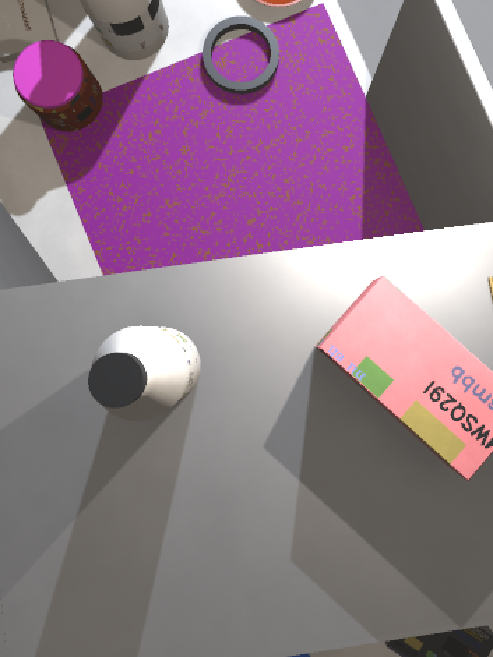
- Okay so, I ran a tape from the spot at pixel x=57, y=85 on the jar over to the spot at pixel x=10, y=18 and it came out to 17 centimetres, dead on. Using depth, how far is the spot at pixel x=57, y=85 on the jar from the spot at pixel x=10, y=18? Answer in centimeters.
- 17 centimetres
